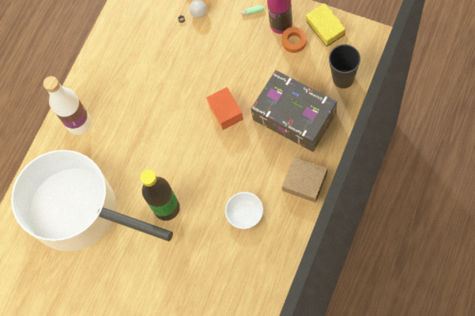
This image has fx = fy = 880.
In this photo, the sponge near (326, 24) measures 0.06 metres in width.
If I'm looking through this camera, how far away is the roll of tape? Approx. 2 metres.
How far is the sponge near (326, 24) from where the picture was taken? Approx. 1.98 metres.
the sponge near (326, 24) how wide 0.06 metres.
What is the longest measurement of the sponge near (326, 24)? Approx. 0.09 metres.
